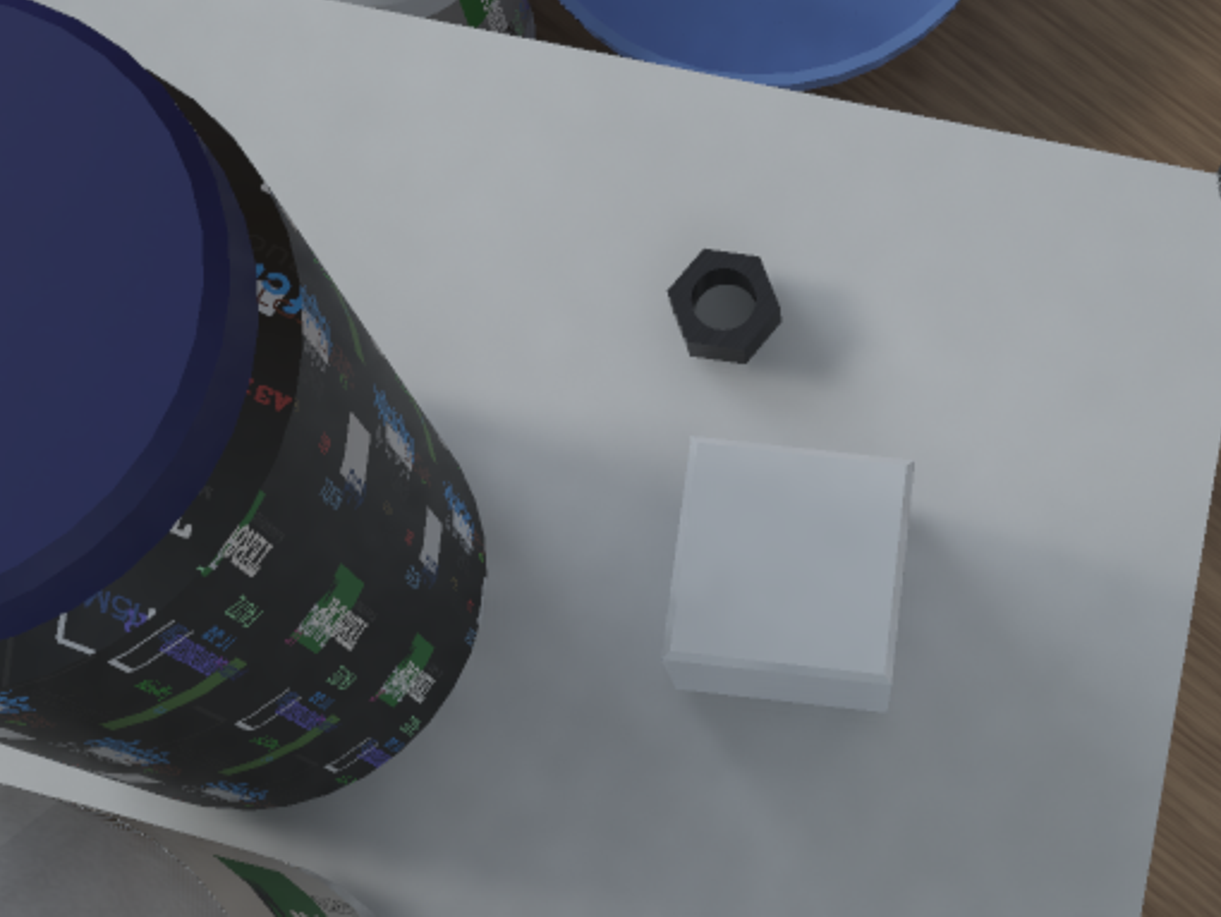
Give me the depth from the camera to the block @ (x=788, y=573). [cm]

32.6 cm

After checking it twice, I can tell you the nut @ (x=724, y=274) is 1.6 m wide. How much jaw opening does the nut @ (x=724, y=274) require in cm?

I think there's been a mix-up: it looks like 1.6 cm, not 1.6 m.

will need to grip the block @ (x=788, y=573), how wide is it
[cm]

3.2 cm

